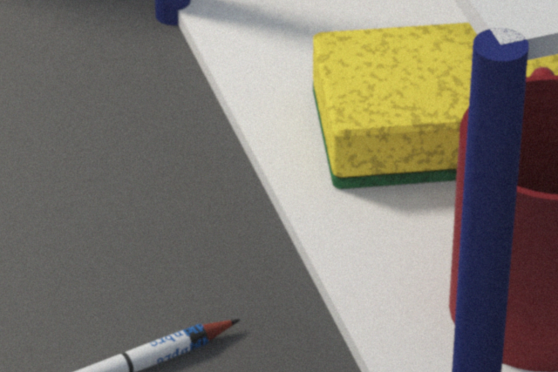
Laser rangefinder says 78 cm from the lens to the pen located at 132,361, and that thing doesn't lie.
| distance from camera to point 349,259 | 82 cm. |
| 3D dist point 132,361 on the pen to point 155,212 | 8 cm. |
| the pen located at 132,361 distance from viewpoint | 78 cm. |
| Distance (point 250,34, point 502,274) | 30 cm. |
